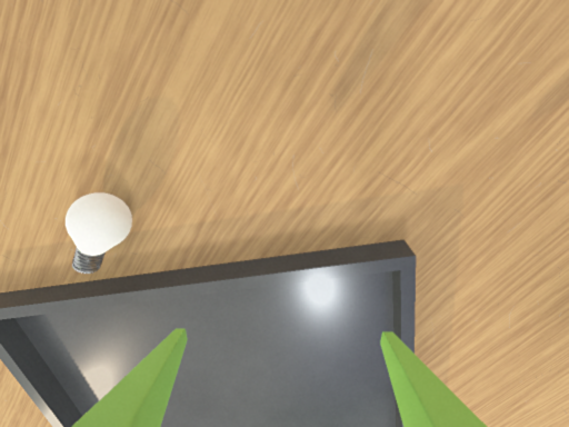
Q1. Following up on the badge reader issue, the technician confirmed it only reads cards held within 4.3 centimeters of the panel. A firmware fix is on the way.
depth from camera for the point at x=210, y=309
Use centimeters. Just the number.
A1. 18.7

